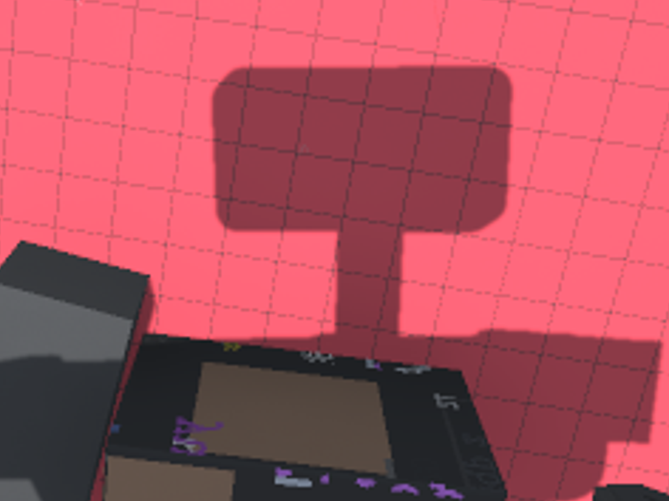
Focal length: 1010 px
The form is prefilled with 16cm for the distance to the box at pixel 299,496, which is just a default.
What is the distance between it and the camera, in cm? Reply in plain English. Close to 20cm.
